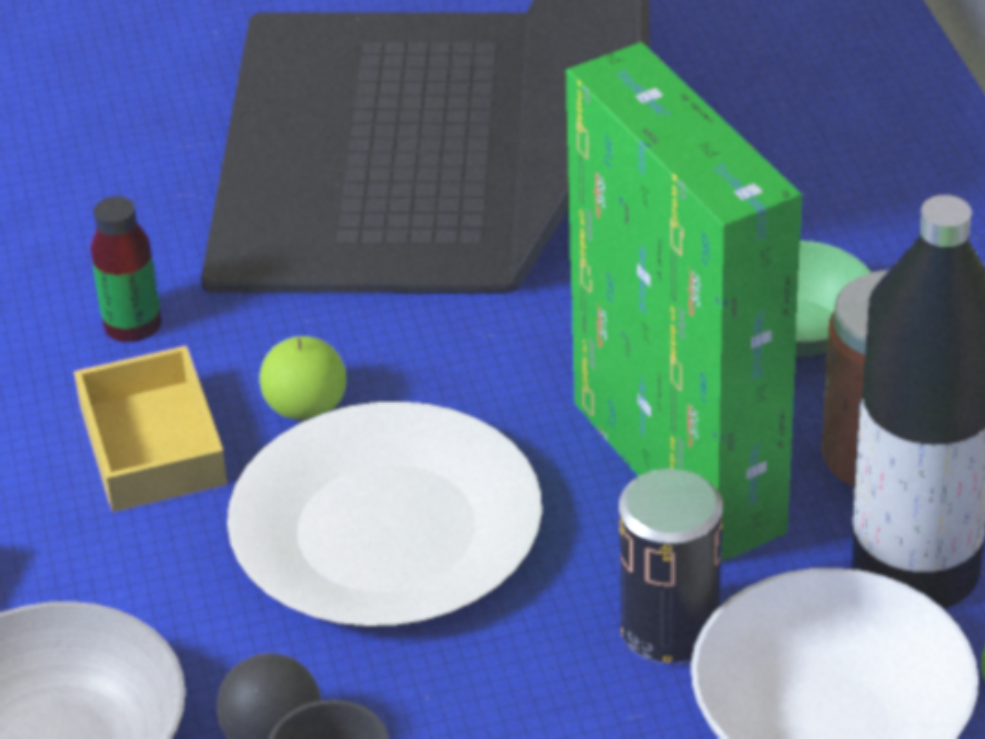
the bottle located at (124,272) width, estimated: 0.04 m
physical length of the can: 0.13 m
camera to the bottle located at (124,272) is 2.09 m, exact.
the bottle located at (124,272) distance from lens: 2.09 m
